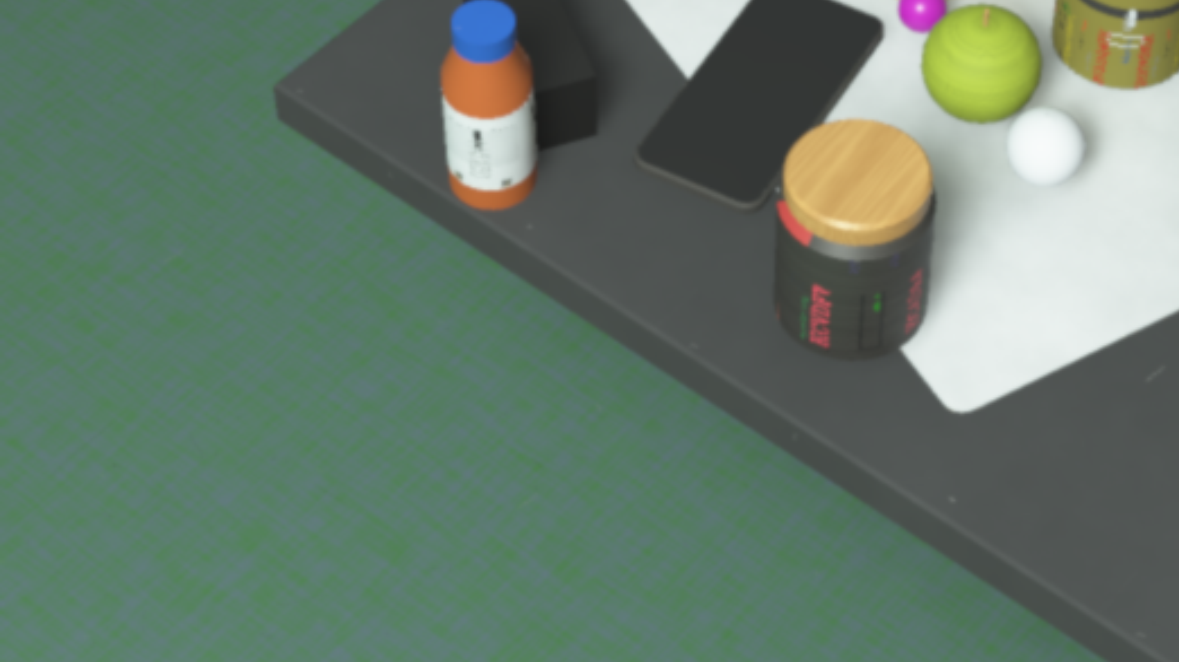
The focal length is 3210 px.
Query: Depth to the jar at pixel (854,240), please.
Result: About 1.47m.
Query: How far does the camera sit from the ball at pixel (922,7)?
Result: The ball at pixel (922,7) sits about 1.67m away.
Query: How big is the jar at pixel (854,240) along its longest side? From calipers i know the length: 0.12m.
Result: 0.12m.
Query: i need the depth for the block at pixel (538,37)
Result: Depth: 1.67m.
